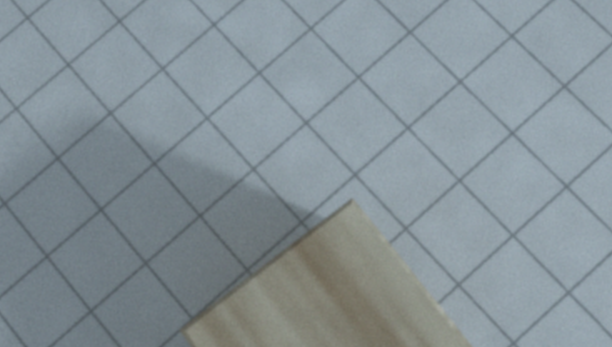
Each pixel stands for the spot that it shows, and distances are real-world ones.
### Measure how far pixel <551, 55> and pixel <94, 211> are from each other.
9.3 centimetres

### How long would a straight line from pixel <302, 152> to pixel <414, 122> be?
2.2 centimetres

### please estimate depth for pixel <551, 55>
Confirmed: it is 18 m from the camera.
It looks closer to 18 centimetres, so I'd double-check that 18 m.

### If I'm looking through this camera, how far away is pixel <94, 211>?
17.3 centimetres

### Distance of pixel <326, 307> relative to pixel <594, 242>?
6.2 centimetres

